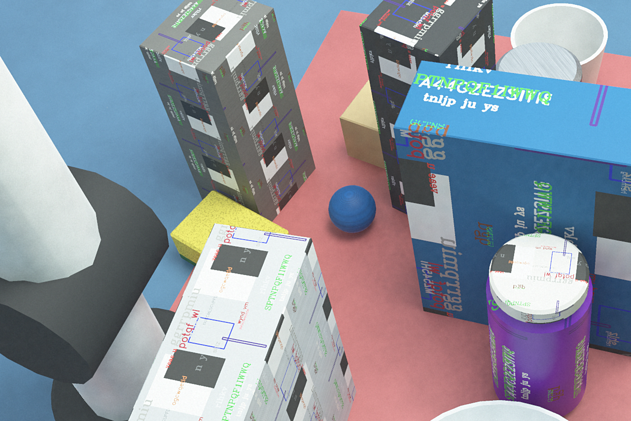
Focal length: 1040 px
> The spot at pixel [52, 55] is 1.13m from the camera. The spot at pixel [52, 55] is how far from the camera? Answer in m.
1.13m.
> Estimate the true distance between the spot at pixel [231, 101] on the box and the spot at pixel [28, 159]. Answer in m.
0.25m.
